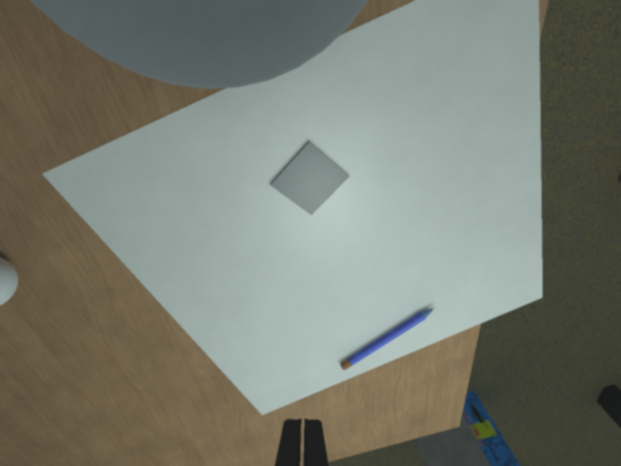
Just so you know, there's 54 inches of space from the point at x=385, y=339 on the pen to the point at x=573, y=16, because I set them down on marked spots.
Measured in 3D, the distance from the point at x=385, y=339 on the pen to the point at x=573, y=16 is 54 inches.
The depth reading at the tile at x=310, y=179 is 12.8 inches.
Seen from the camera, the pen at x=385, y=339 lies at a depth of 17.8 inches.
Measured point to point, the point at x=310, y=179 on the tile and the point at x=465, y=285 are 9.3 inches apart.
